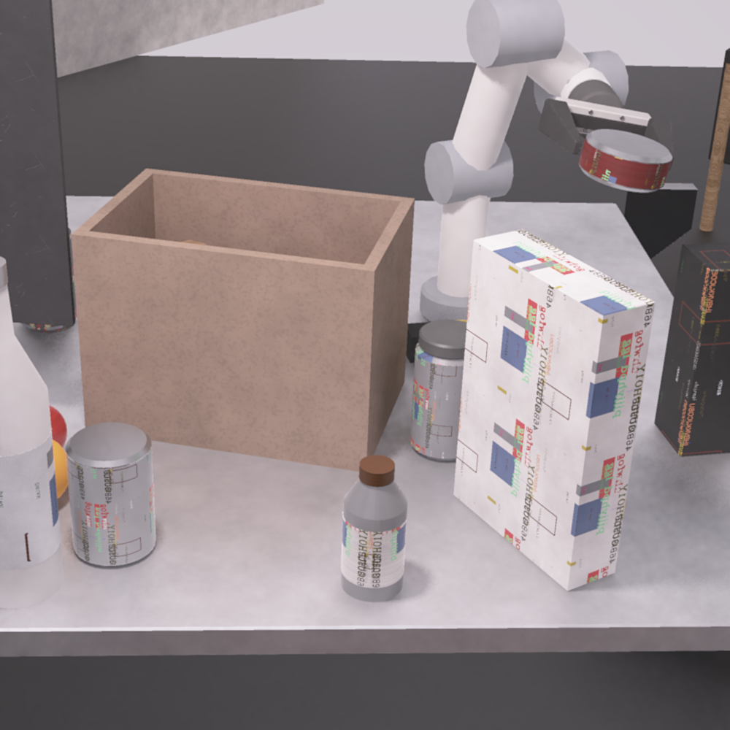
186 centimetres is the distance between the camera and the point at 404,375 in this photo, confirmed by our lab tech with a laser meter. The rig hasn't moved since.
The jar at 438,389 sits 163 centimetres from the camera.
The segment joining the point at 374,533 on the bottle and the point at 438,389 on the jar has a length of 30 centimetres.
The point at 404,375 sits 186 centimetres from the camera.
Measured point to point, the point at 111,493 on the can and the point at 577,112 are 77 centimetres apart.
